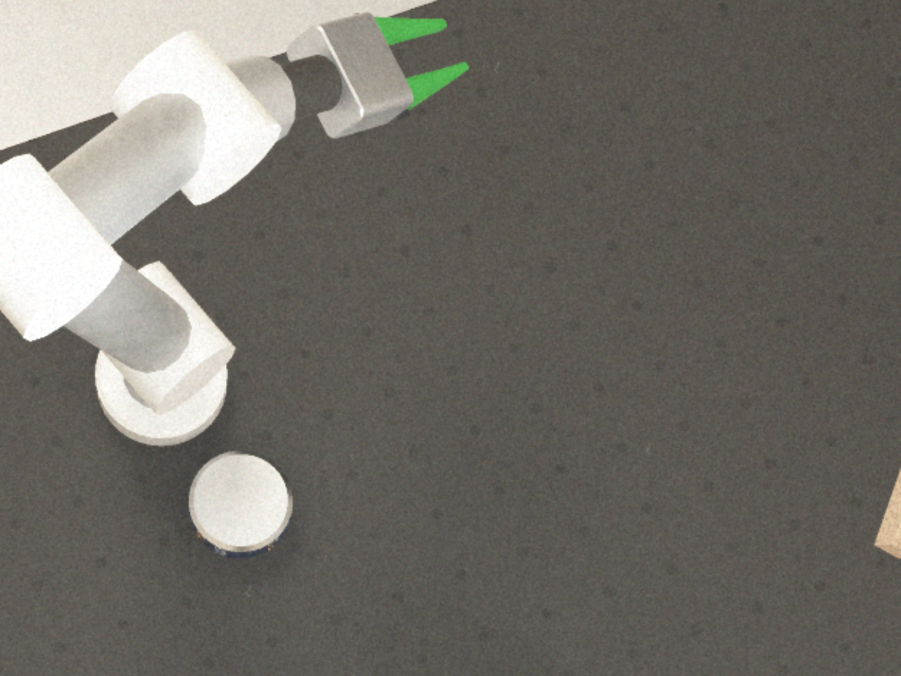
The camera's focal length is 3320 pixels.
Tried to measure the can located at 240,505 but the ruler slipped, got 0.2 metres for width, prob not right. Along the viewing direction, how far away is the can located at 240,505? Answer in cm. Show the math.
True size ≈ 8.3 cm
Edge pixels: (189, 505), (291, 505)
Apparent size = 291 - 189 = 102 px
Depth = focal length × true size / apparent size = 3320 × 8.3 / 102 = 270.2 cm
